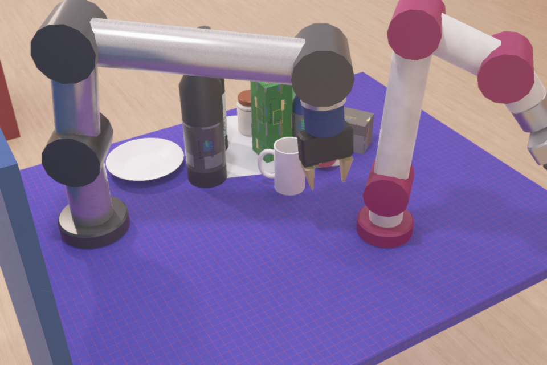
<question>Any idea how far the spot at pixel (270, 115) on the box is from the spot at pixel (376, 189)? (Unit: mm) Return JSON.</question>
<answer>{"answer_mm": 354}</answer>
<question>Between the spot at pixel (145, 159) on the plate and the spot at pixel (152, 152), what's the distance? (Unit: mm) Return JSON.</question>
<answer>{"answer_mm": 30}</answer>
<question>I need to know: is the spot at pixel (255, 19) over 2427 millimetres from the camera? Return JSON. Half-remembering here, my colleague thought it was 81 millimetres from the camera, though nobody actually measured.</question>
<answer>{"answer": true}</answer>
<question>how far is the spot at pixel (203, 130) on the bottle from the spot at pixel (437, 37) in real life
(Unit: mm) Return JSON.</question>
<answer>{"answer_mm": 544}</answer>
